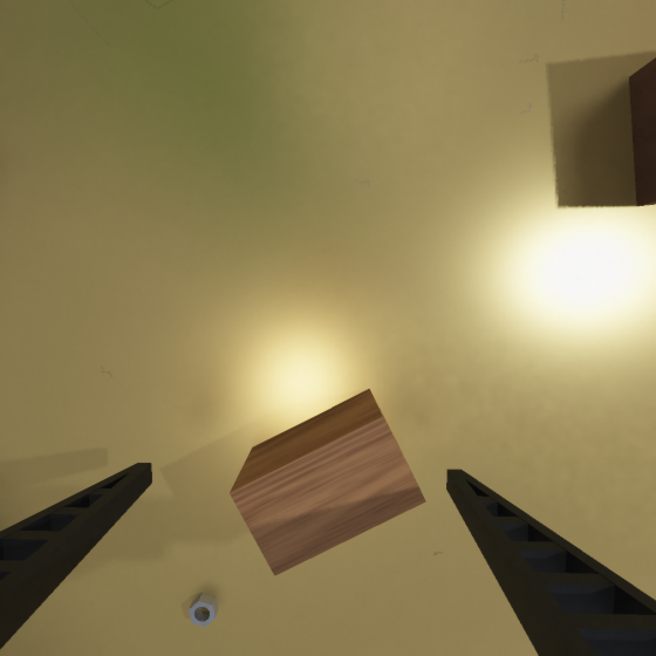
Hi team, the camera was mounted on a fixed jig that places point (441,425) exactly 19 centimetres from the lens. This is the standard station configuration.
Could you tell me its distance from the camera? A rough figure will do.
The distance between the lens and point (441,425) is 19 centimetres.

